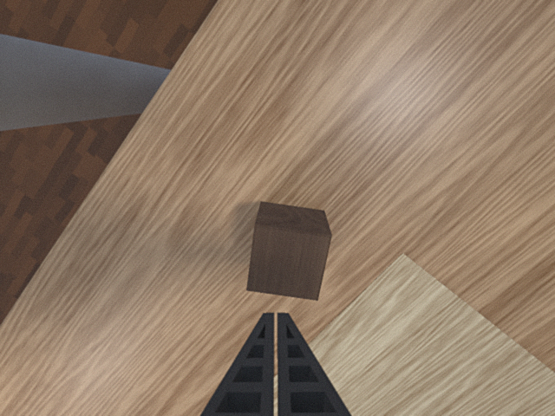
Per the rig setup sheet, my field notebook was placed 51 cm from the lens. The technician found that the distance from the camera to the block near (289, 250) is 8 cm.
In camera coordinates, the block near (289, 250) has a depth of 8 cm.
